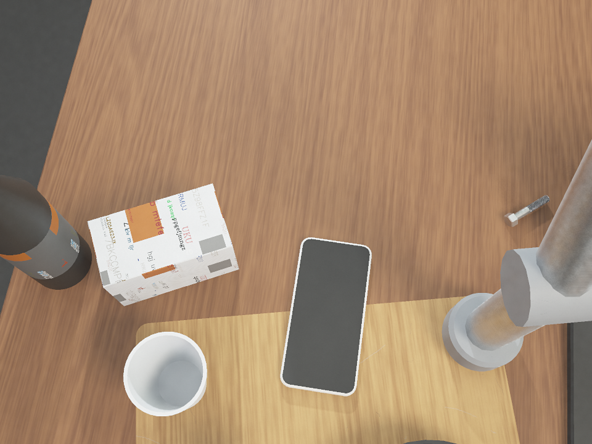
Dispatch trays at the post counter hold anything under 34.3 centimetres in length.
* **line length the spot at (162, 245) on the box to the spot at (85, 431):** 18.7 centimetres
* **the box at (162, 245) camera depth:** 56.5 centimetres
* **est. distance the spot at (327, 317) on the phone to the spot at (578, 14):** 47.2 centimetres
